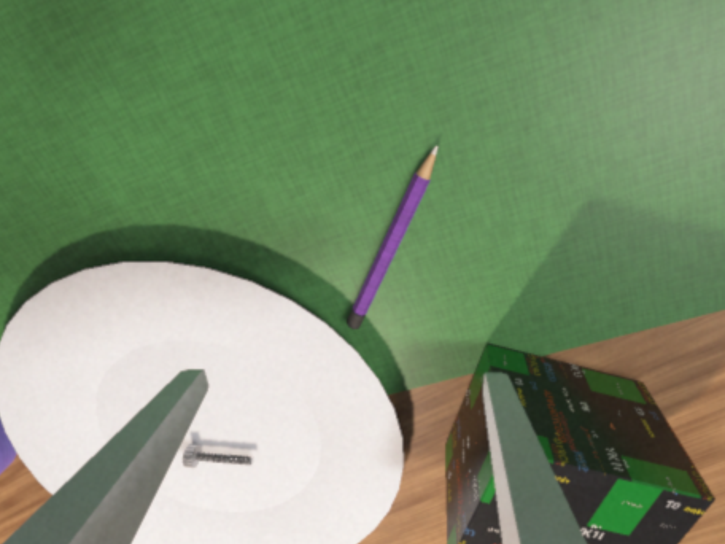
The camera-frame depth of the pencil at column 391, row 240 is 23.4 cm.
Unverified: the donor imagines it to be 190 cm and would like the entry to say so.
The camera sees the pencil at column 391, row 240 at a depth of 23.4 cm.
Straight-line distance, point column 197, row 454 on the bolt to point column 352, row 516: 10.8 cm.
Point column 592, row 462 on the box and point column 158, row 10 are 26.2 cm apart.
